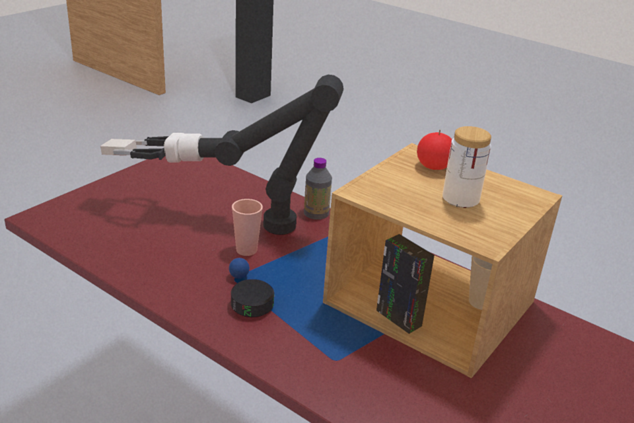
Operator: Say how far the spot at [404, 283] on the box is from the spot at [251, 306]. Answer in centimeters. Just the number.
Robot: 29.3
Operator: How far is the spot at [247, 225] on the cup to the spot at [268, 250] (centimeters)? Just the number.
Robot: 10
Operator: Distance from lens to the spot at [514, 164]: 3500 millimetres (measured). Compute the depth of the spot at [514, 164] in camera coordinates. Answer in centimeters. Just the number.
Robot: 350
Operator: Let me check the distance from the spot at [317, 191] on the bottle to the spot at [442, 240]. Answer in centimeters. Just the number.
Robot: 48.3
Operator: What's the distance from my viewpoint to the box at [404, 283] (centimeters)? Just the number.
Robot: 122.2
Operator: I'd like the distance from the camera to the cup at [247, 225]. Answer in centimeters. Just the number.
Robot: 140
